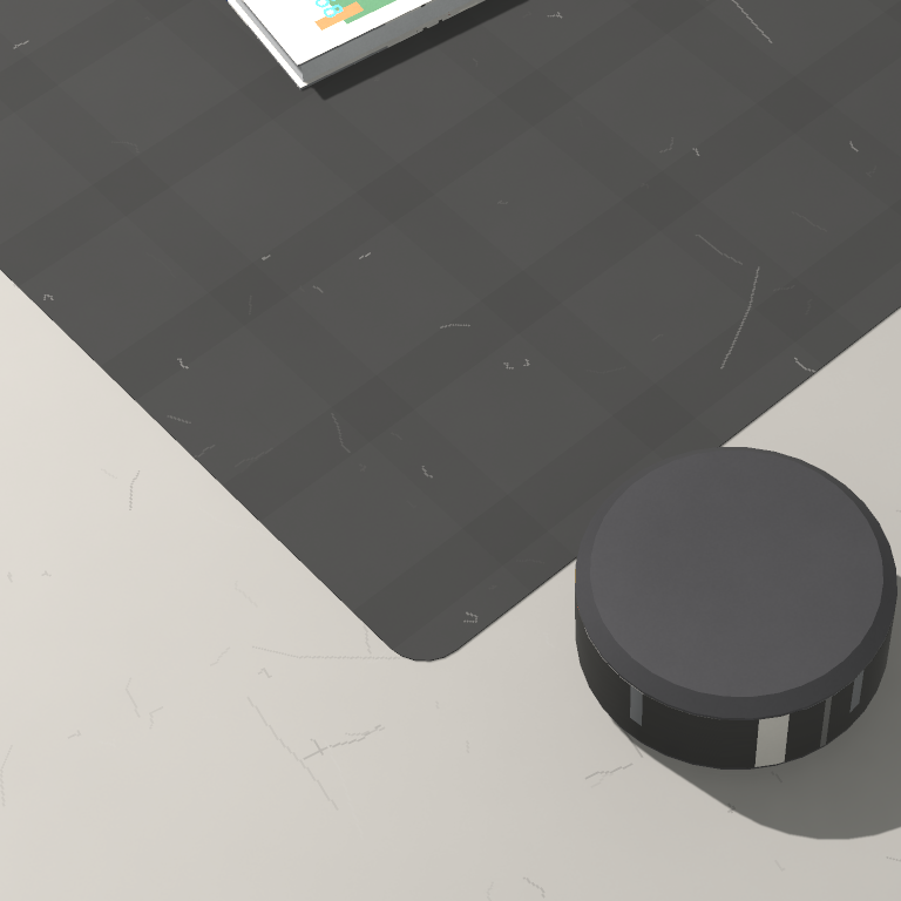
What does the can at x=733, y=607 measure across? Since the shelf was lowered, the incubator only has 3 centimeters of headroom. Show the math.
Distance ≈ 74.4 cm
Opposite edges: (575, 608), (894, 608)
Apparent size = 894 - 575 = 319 px
Focal length ≈ 2850 px
Real size = distance * apparent size / focal length = 74.4 * 319 / 2850 = 8.3 cm
